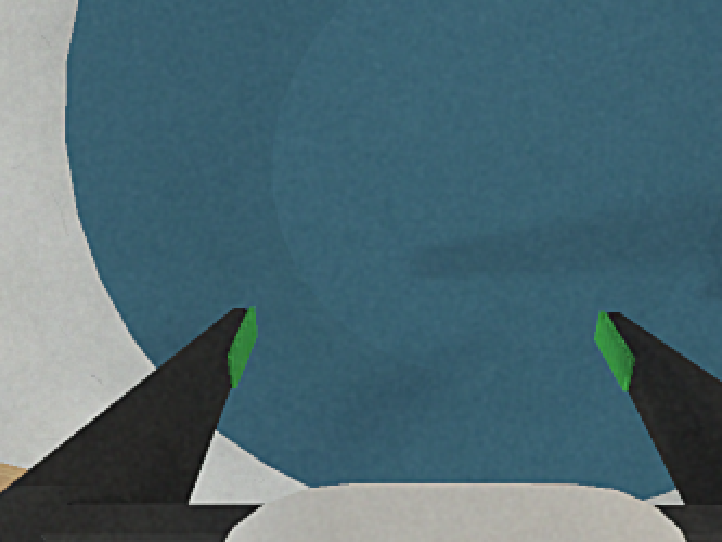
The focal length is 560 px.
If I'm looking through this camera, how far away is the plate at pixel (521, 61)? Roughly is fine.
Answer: 14 cm
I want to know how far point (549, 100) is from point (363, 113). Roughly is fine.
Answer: 5 cm
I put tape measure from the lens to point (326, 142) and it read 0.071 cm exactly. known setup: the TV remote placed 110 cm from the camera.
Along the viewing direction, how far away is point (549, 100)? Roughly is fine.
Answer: 14 cm
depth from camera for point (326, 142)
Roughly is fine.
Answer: About 15 cm, going by the photo. Is 0.071 cm a typo?
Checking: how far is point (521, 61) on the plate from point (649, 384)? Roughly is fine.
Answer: 8 cm
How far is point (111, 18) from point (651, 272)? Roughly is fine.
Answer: 16 cm
